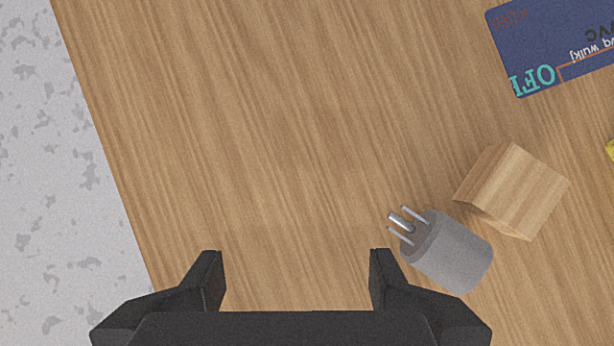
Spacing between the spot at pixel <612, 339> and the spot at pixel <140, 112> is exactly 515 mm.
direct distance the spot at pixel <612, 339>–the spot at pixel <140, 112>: 515 mm
